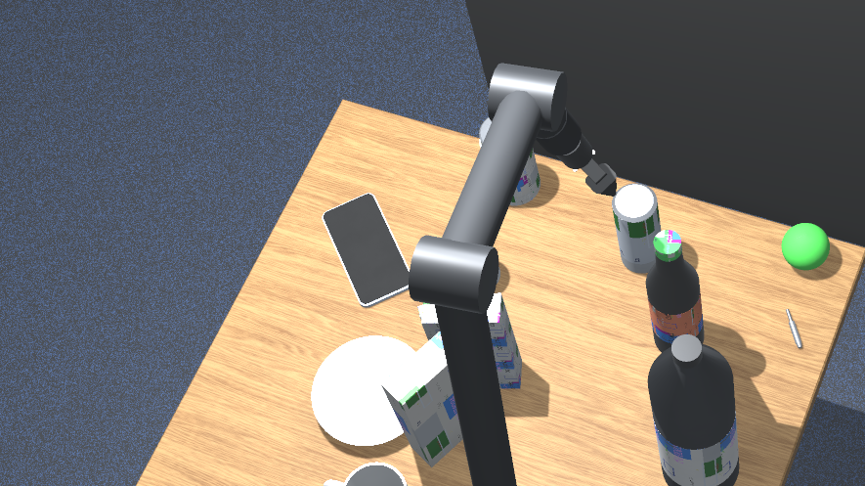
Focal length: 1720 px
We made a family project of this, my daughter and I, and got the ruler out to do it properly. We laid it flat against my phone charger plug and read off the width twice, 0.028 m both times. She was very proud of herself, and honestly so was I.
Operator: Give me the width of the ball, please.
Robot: 0.05 m
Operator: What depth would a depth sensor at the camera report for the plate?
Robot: 2.09 m
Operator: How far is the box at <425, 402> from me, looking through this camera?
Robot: 1.91 m
